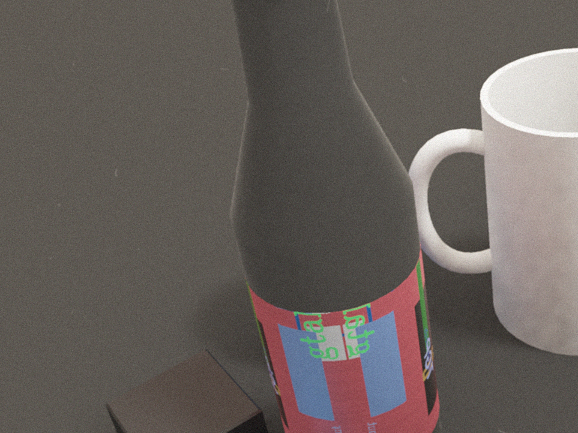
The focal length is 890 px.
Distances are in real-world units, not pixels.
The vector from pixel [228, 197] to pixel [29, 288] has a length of 5.2 inches.
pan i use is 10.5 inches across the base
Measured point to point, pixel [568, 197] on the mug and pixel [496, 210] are 1.6 inches apart.
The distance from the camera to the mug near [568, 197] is 13.9 inches.
